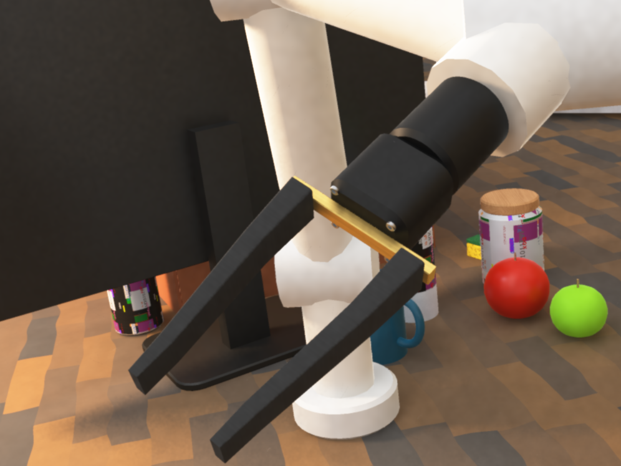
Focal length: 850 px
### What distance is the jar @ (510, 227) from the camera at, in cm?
Estimated at 107.7 centimetres.

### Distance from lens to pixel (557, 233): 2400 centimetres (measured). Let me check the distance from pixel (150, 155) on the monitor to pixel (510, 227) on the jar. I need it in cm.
Somewhere around 45.8 centimetres.

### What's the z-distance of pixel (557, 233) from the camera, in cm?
That 2400 centimetres doesn't fit this picture. I'd estimate 130.8 centimetres.

